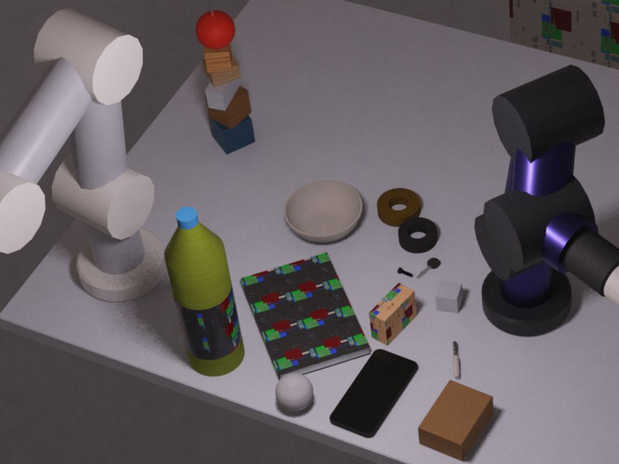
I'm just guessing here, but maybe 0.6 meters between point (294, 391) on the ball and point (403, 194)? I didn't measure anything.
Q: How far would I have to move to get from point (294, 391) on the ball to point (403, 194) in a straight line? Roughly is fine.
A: 0.5 meters.
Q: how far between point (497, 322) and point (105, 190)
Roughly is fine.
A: 0.6 meters.
